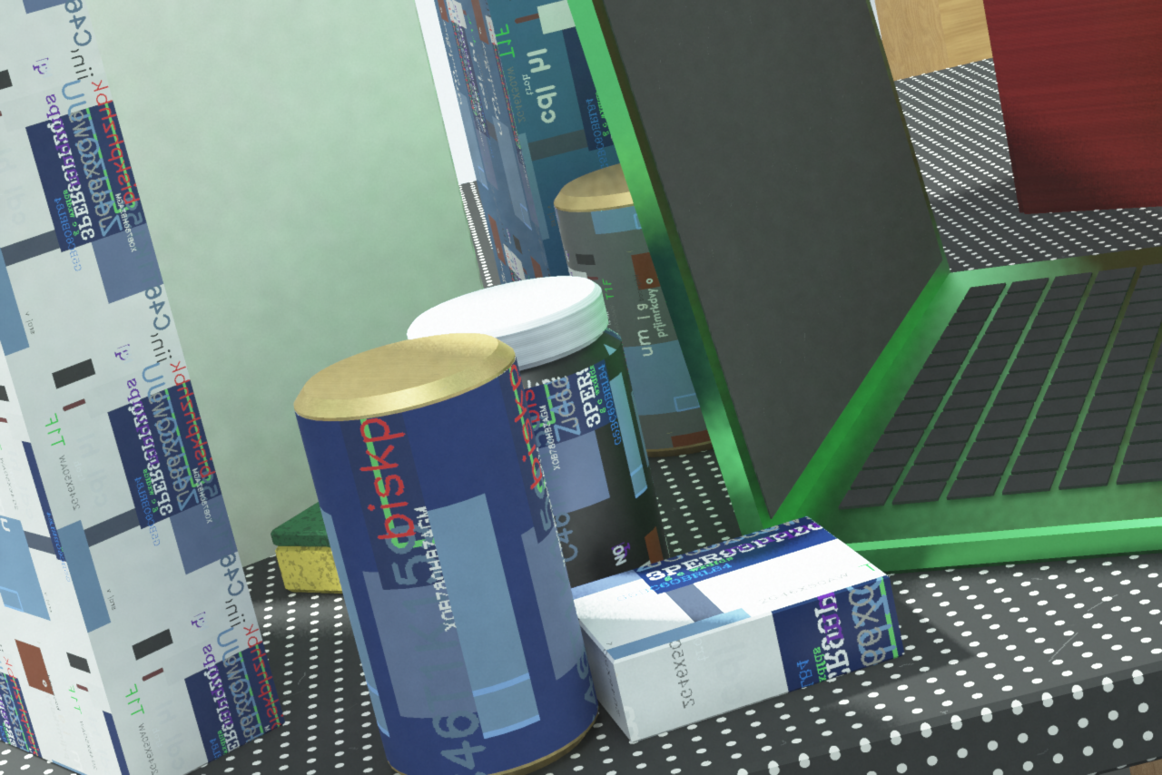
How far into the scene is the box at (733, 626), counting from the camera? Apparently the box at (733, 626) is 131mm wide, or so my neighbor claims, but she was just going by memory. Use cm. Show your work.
Real span ≈ 9.5 cm
Endpoints: (590, 669), (889, 577)
Span in pixels = √((889 − 590)² + (669 − 577)²) = 313 px
Focal length ≈ 2340 px
Depth = focal length × real span / span in pixels = 2340 × 9.5 / 313 = 71.0 cm
